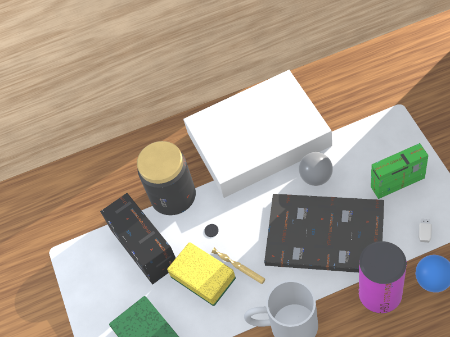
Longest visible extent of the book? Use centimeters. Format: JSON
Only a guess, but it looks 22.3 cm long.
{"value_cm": 18.2}

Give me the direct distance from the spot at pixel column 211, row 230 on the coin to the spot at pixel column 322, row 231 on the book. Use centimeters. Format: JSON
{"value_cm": 18.4}

